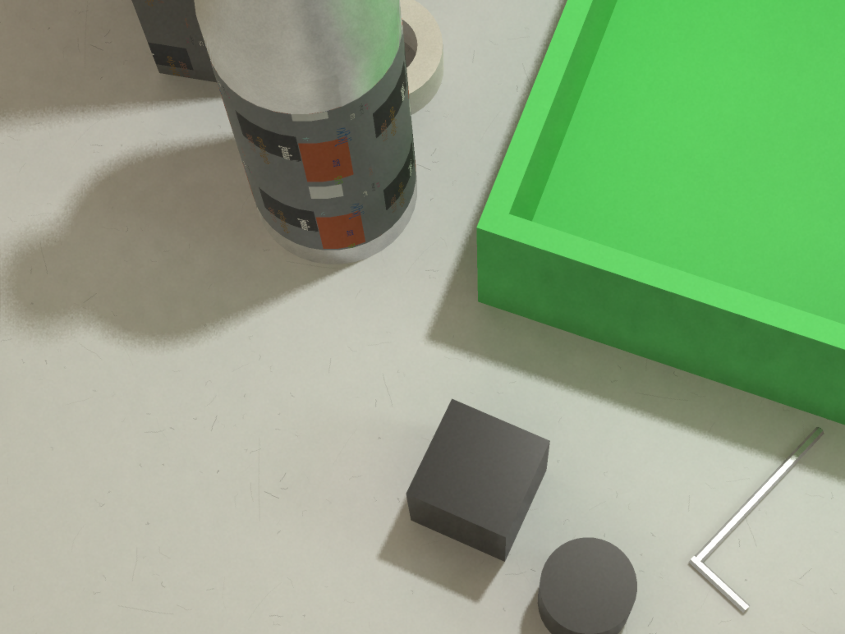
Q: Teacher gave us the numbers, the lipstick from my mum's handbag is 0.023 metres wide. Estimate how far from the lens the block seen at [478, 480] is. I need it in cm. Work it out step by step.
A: Actual size ~ 4.4 cm
Endpoints: (424, 455), (531, 503)
Size in the image = sqrt((531 - 424)**2 + (503 - 455)**2) = 117 px
Focal length ~ 1610 px
Distance = focal length * actual size / size in the image = 1610 * 4.4 / 117 = 60.5 cm
